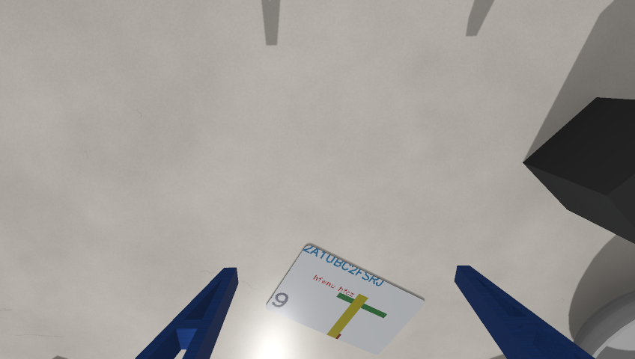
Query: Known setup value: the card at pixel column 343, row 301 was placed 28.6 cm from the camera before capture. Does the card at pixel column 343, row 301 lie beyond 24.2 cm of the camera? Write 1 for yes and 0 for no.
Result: 1
